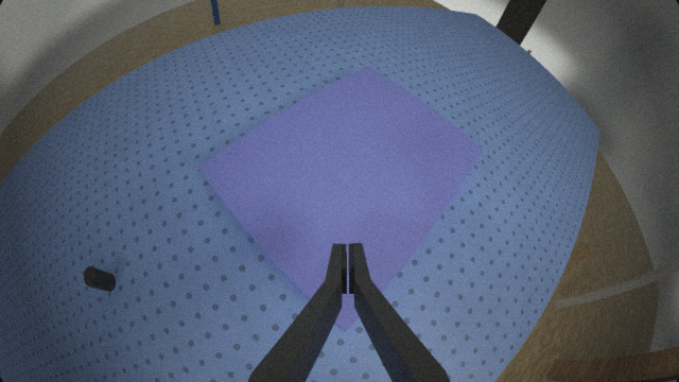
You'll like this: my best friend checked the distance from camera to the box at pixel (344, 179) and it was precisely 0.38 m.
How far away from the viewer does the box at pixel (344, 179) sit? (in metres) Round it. 0.38 m
